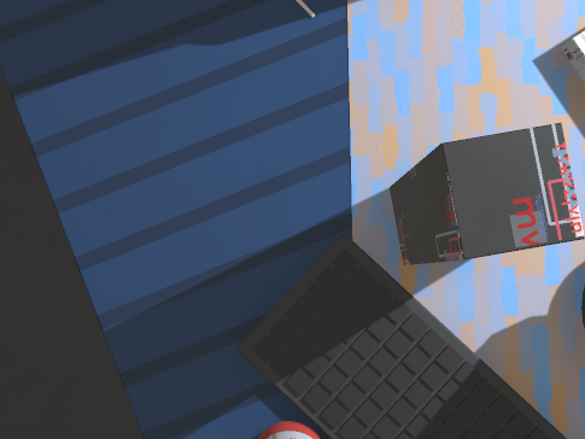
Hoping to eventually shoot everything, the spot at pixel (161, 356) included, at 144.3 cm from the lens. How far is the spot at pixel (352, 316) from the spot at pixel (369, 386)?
5.7 cm

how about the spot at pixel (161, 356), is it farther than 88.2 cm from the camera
no

